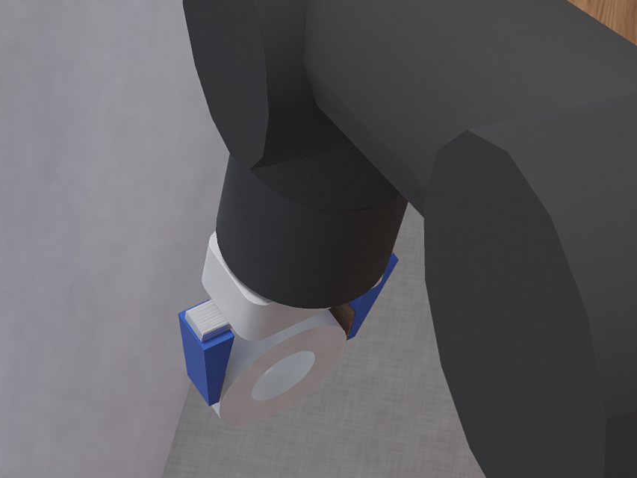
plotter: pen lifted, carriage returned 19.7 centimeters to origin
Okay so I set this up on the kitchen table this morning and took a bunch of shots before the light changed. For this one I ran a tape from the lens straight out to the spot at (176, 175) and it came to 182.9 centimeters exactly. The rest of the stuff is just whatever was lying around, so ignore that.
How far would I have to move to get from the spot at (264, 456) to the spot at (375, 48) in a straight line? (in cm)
146.2 centimeters
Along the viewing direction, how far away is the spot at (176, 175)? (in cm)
182.9 centimeters
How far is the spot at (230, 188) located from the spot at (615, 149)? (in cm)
34 centimeters
